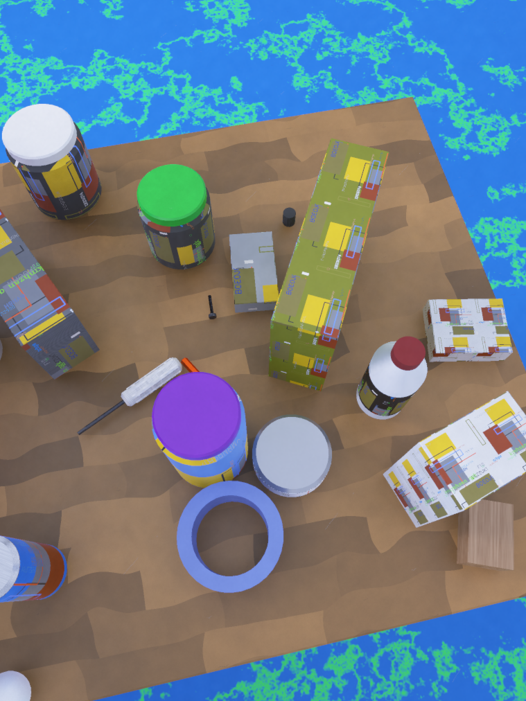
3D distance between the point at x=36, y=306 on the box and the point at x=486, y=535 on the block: 515 mm
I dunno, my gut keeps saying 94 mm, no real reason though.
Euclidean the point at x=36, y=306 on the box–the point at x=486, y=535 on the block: 515 mm
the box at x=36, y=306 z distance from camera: 594 mm
